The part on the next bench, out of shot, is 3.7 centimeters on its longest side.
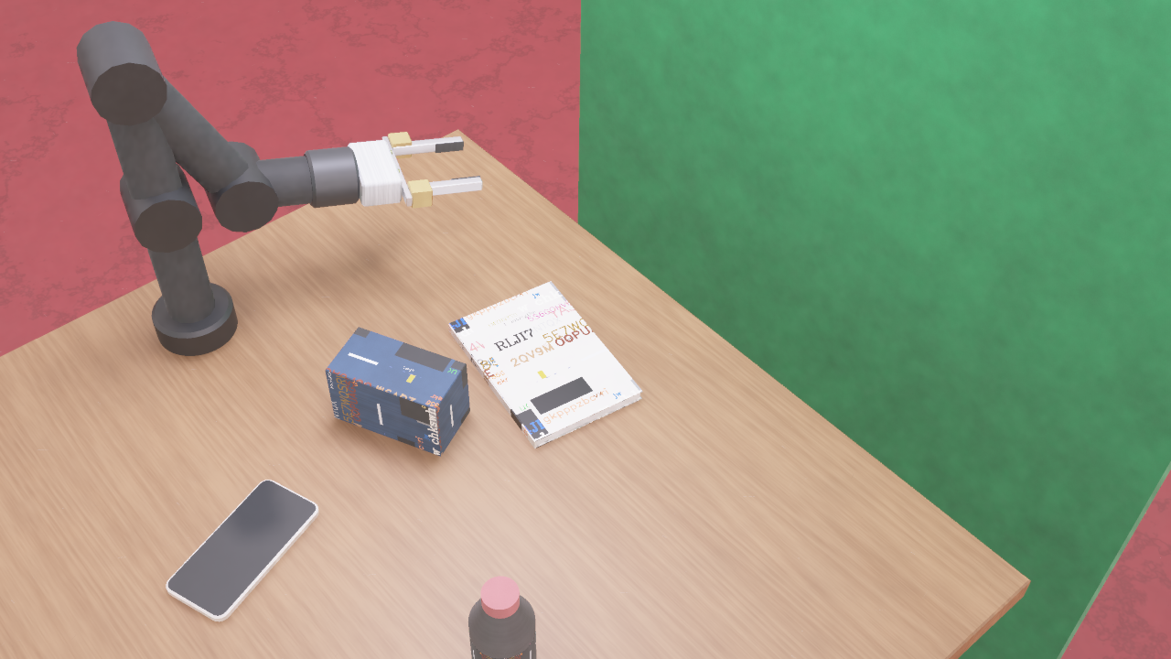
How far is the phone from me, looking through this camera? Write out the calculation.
Physical span ≈ 14.0 cm
Edge pixels: (191, 606), (293, 491)
Span in pixels = √((293 - 191)² + (606 - 491)²) = 154 px
Focal length ≈ 1270 px
Depth = focal length × physical span / span in pixels = 1270 × 14.0 / 154 = 115.5 cm
